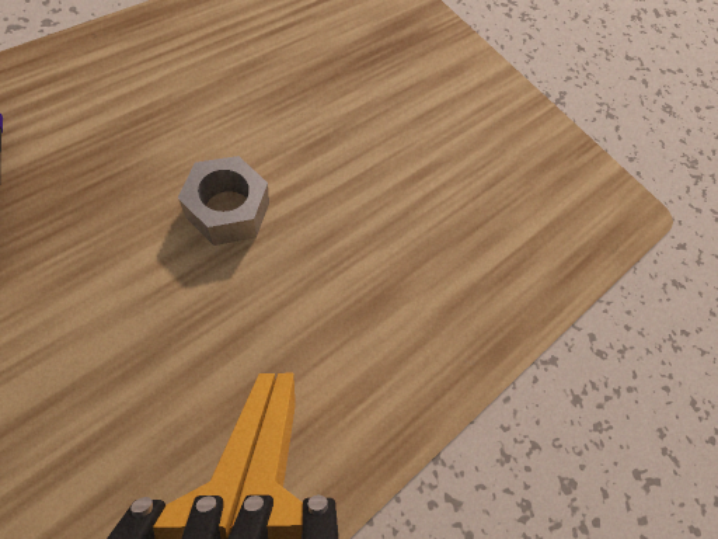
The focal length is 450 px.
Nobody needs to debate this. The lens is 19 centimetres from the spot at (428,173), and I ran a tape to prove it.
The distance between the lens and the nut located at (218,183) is 17 centimetres.
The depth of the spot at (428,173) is 19 centimetres.
